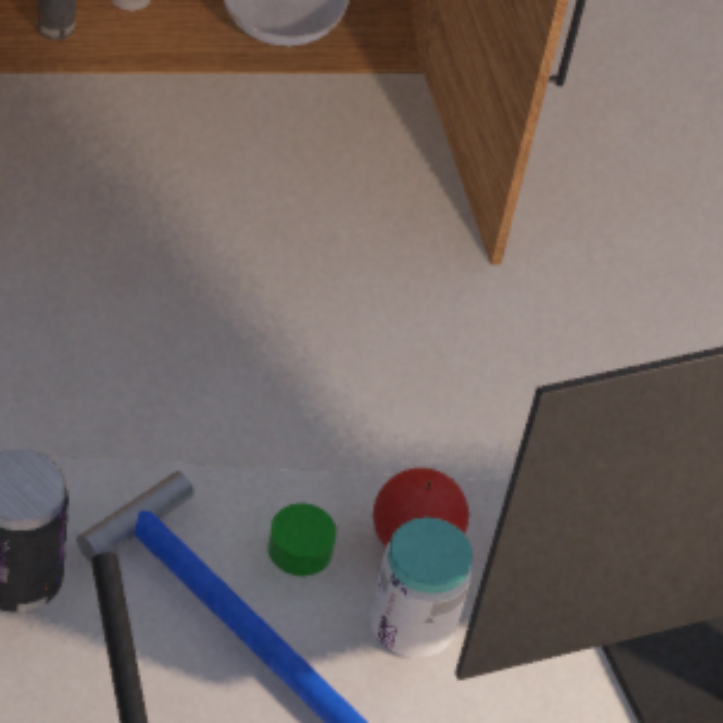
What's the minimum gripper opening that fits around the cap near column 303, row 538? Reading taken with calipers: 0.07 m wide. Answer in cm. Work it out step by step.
Real size = 7.0 cm (your figure)
There's nothing to calculate: the width is 7.0 cm.
